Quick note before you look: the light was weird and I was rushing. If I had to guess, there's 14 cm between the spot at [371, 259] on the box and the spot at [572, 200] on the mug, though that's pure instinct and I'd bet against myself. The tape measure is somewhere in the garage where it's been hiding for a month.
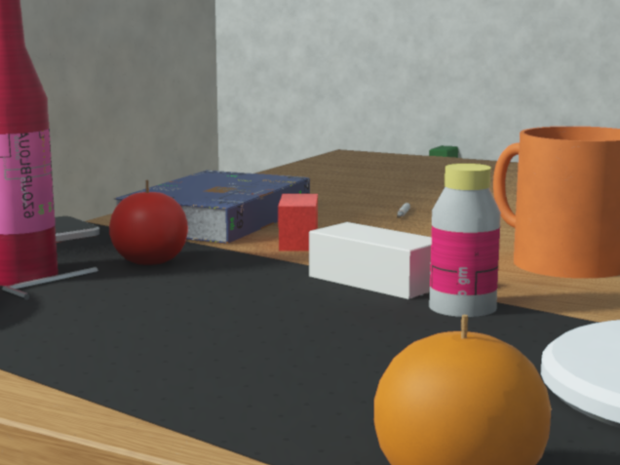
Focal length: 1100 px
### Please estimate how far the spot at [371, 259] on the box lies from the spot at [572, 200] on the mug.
Roughly 16 cm.

